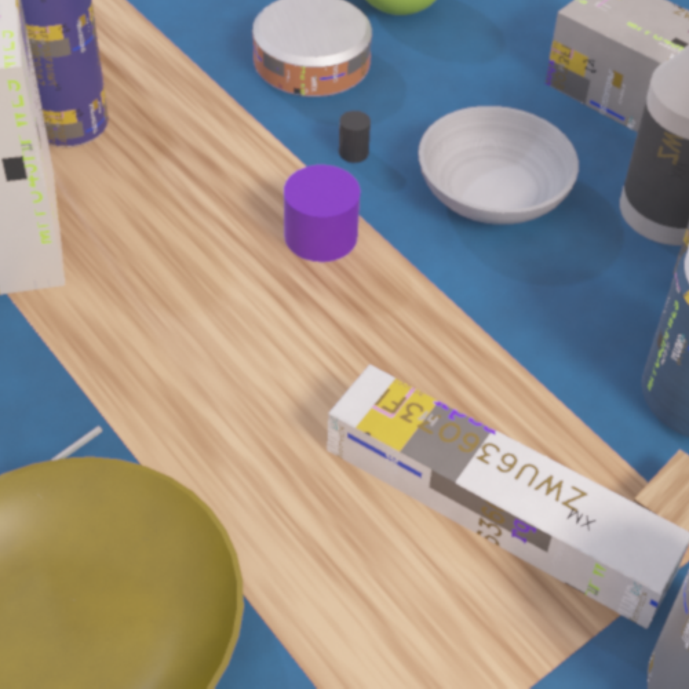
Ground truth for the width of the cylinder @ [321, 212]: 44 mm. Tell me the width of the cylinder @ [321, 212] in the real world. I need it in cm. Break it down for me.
Real size: about 4.4 cm (as stated)
So the width is 4.4 cm.
